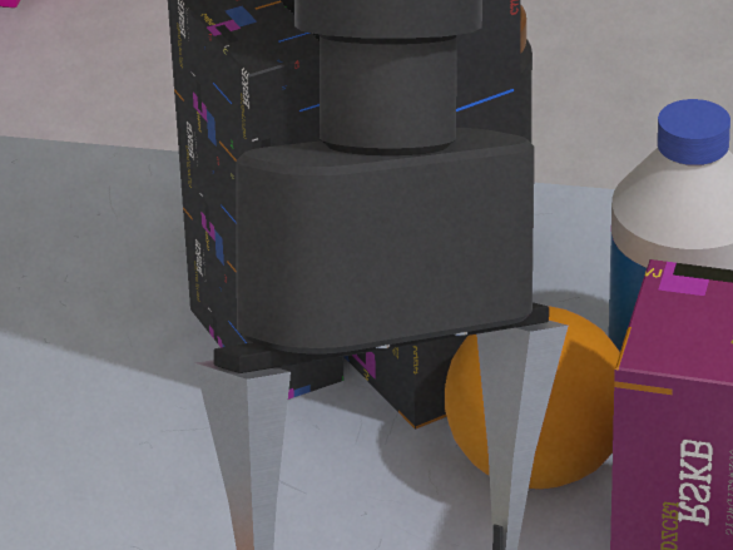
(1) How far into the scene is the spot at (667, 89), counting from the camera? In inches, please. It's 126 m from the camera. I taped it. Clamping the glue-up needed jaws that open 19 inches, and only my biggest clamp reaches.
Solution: About 126 inches, going by the photo. Is 126 m a typo?
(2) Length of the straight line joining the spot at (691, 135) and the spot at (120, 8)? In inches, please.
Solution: 82.2 inches
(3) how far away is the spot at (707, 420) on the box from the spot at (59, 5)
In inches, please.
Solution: 87.1 inches
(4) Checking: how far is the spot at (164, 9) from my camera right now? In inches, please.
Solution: 131.8 inches
